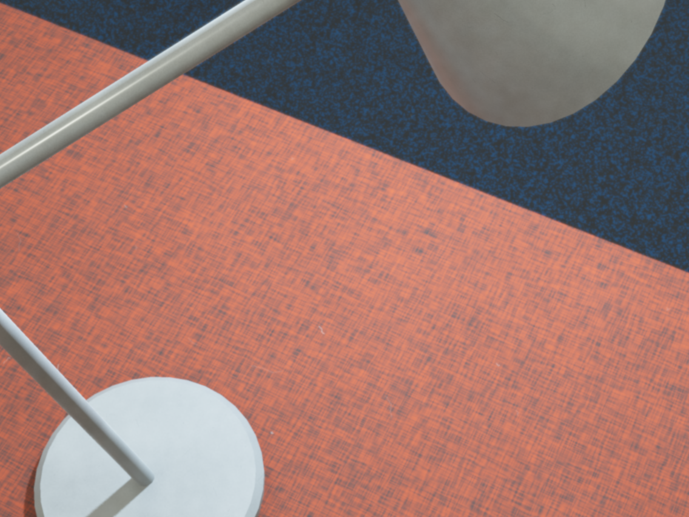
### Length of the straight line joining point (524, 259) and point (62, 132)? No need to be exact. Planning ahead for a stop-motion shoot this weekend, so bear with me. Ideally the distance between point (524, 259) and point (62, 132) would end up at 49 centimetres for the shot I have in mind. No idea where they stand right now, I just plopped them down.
47 centimetres.

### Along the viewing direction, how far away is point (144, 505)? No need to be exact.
81 centimetres.

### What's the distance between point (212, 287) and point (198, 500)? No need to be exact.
17 centimetres.

